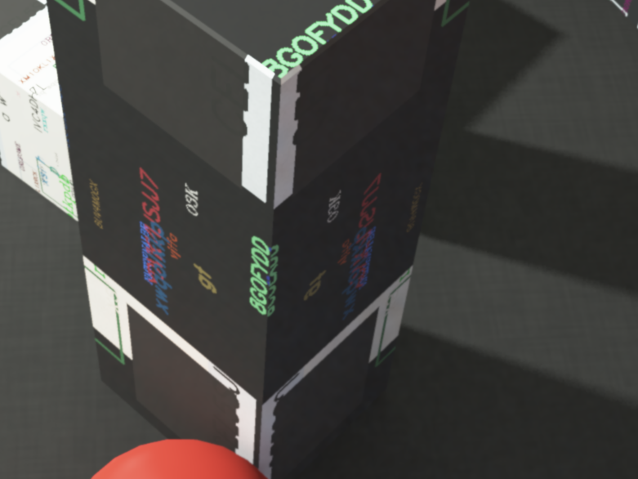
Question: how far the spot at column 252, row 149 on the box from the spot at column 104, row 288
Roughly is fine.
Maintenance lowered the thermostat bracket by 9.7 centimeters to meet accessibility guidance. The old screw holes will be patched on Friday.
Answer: about 13 centimeters

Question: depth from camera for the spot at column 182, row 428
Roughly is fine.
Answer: about 42 centimeters

